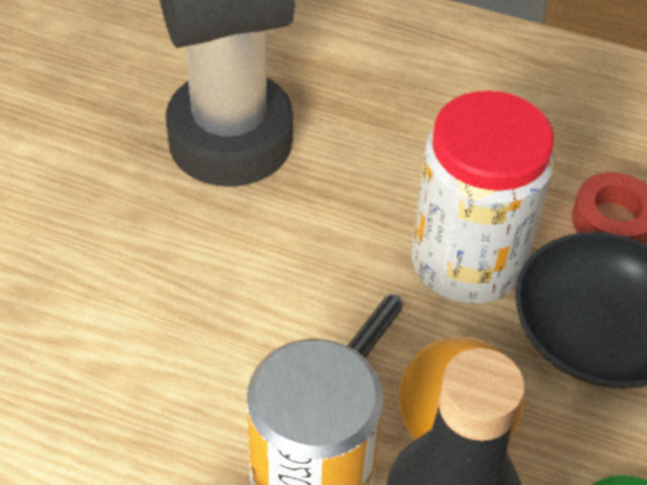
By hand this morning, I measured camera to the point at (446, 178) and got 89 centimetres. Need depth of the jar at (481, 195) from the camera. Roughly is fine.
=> 88 centimetres
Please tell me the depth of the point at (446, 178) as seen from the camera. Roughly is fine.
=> 89 centimetres
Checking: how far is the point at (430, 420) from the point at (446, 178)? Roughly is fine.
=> 19 centimetres
